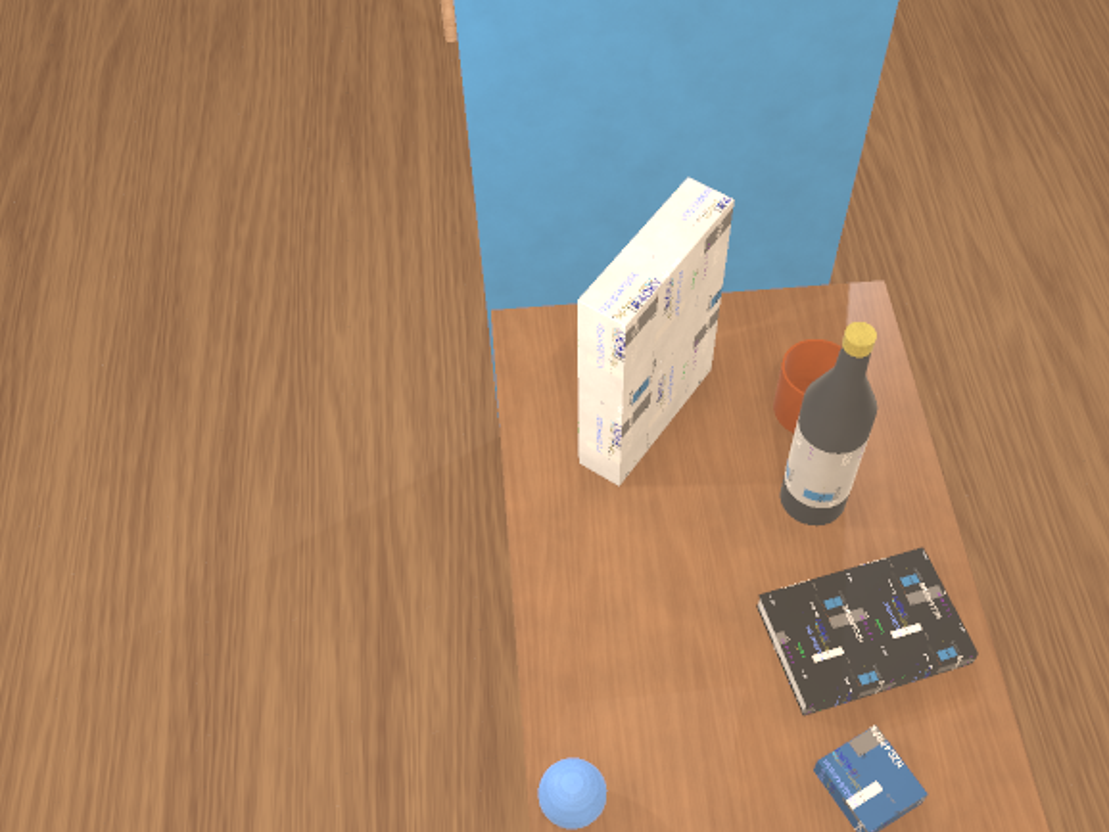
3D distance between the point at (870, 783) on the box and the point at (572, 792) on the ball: 294 mm
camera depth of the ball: 1179 mm
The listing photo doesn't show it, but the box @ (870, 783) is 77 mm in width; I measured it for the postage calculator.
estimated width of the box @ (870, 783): 77 mm
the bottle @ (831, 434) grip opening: 72 mm
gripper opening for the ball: 62 mm
